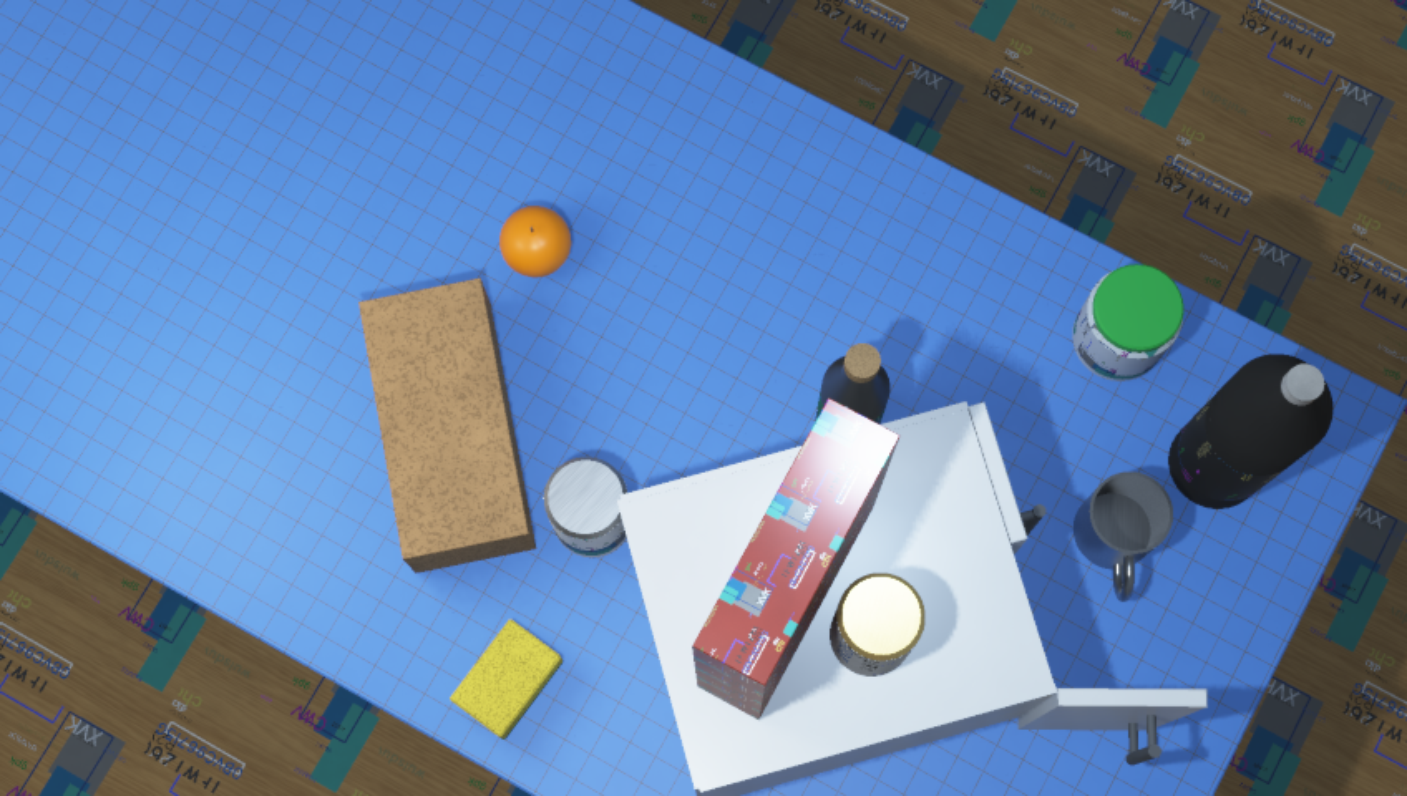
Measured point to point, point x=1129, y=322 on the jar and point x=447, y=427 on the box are 2 ft apart.
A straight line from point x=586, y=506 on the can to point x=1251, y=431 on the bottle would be 1.9 ft long.
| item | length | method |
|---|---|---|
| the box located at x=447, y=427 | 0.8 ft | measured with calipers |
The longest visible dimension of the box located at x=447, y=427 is 0.8 ft.
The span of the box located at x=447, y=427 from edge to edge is 0.4 ft.
